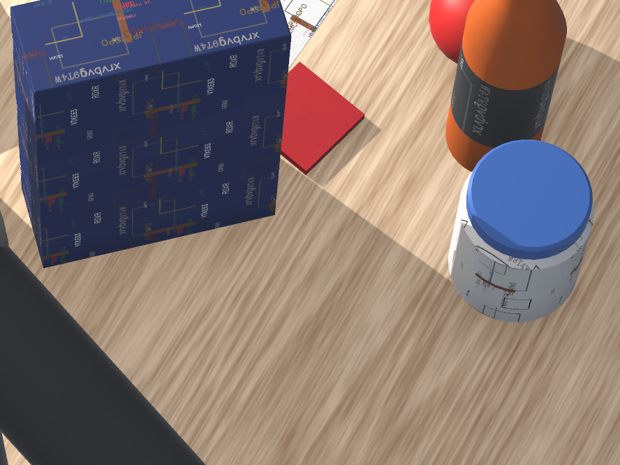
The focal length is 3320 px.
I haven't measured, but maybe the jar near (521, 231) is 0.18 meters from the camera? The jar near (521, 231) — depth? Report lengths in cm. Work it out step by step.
Real size ≈ 7.9 cm
Endpoints: (455, 217), (586, 244)
Apparent size = sqrt((586 - 455)^2 + (244 - 217)^2) = 134 px
Distance = focal length * real size / apparent size = 3320 * 7.9 / 134 = 195.7 cm
